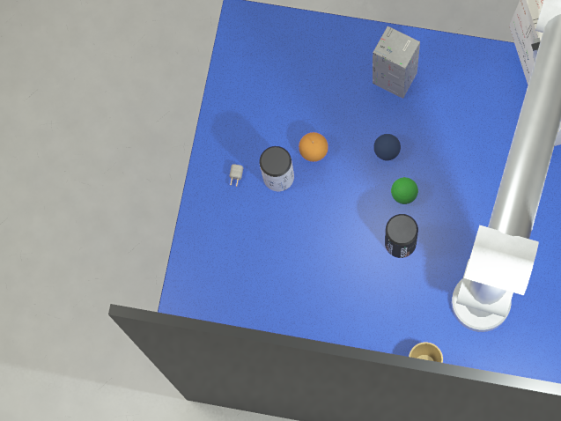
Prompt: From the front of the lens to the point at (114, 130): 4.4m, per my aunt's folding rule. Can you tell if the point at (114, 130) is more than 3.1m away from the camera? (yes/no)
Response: Yes

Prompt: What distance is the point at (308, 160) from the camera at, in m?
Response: 3.4

